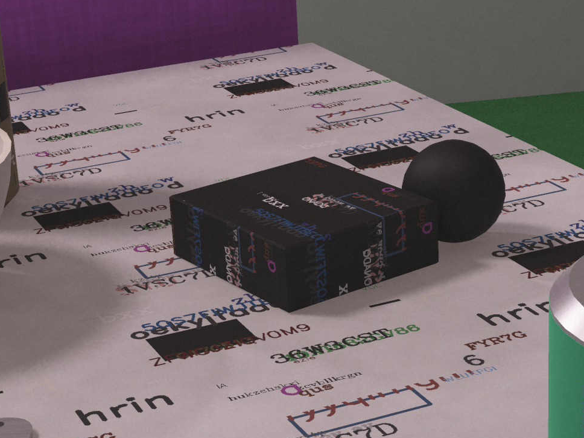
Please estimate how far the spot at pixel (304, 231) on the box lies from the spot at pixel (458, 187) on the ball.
~7.1 cm
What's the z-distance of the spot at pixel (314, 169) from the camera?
Roughly 67 cm.
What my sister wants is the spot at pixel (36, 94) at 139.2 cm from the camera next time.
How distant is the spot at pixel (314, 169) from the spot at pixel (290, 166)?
1.1 cm or so.
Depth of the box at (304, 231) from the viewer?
Looks like 59.9 cm.
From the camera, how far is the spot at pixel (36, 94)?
91.3 cm.
